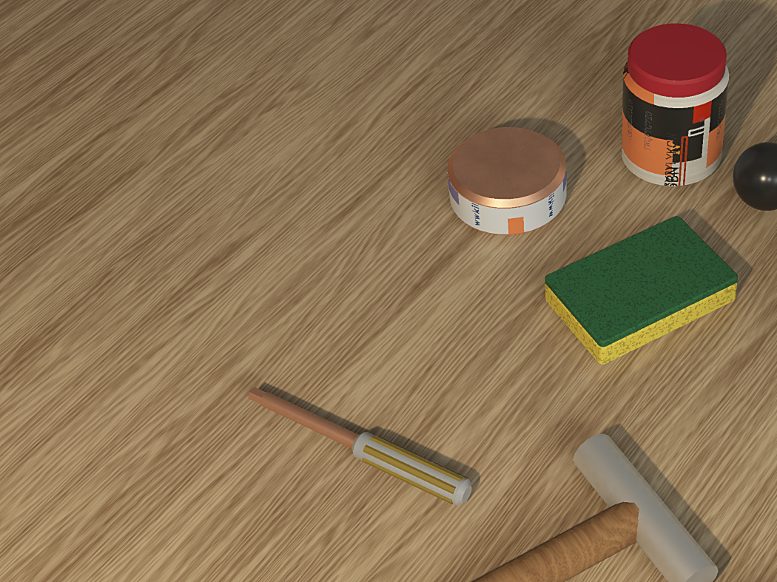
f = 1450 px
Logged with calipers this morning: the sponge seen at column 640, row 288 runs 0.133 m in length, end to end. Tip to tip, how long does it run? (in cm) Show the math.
Physical size = 13.3 cm (your figure)
There's nothing to calculate: the length is 13.3 cm.
